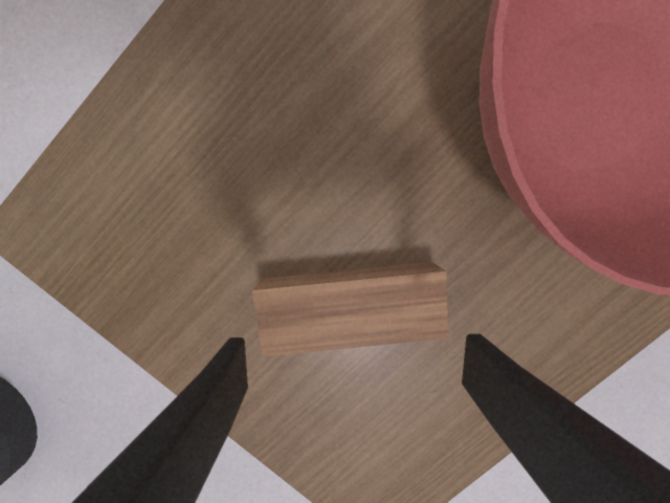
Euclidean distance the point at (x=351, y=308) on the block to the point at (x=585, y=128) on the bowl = 16.4 cm.
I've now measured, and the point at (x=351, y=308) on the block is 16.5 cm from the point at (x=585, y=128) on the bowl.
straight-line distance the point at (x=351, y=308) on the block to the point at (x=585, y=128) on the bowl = 16.5 cm.
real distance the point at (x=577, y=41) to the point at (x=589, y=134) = 4.9 cm.
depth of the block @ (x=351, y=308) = 16.2 cm.
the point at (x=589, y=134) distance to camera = 16.4 cm.
